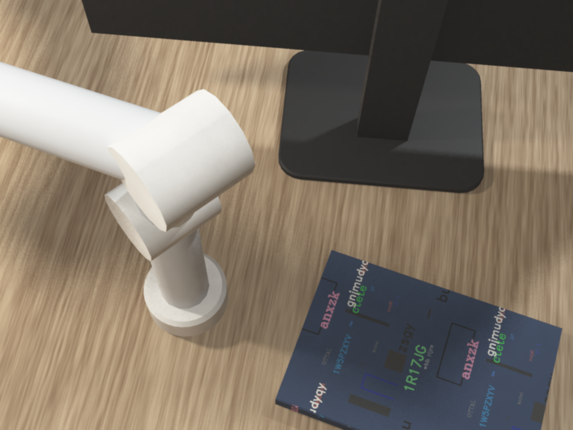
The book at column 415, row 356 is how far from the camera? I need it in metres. 0.719 meters
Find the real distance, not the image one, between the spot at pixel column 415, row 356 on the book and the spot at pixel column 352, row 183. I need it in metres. 0.2 meters
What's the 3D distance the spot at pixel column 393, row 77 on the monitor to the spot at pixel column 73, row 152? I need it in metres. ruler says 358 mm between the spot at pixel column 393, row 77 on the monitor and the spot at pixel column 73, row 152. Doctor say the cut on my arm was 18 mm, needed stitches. 0.358 meters
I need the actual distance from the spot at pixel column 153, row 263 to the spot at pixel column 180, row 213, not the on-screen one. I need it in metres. 0.204 meters
